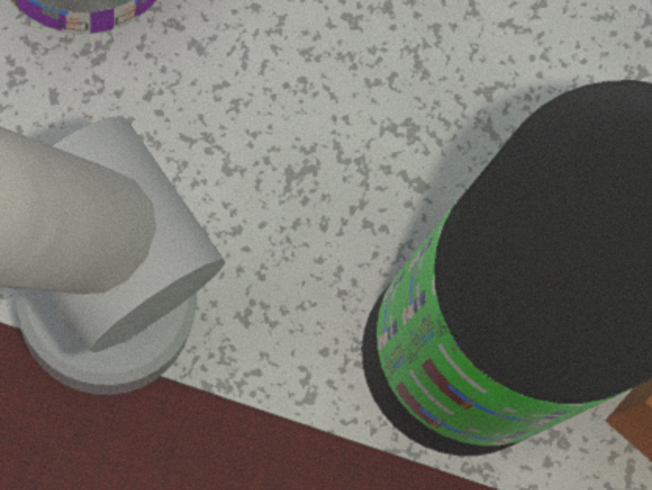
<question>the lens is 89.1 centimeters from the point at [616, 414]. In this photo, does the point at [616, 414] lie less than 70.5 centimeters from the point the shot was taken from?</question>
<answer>nope</answer>
